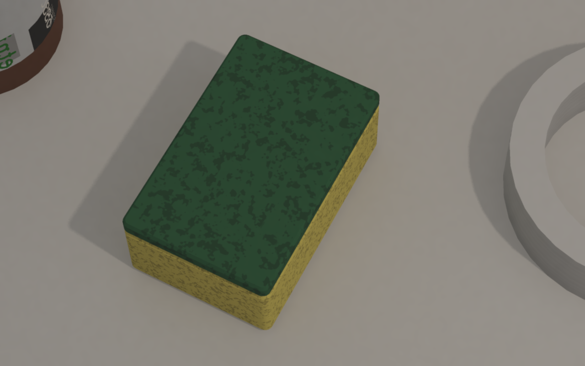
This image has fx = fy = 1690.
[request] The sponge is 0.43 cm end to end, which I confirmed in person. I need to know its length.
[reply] 0.43 cm can't be right. It looks like about 9.3 cm.
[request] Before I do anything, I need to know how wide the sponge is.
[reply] about 6.4 cm
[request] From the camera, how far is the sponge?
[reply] about 58.1 cm
